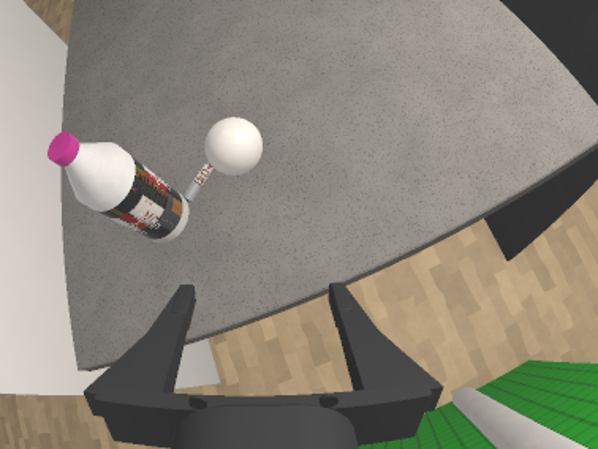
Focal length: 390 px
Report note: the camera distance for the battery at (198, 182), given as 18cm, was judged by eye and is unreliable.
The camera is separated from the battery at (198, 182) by 45cm.
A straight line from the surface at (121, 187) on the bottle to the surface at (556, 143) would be 46cm long.
